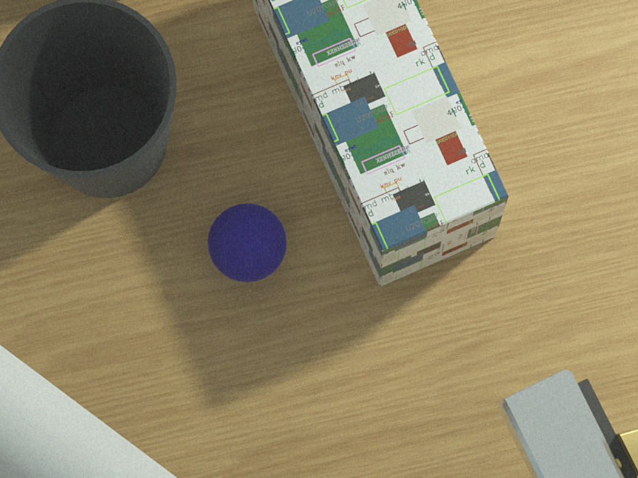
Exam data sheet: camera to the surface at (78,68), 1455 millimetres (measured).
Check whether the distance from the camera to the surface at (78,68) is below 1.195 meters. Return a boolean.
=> False
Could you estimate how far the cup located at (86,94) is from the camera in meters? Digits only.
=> 1.492
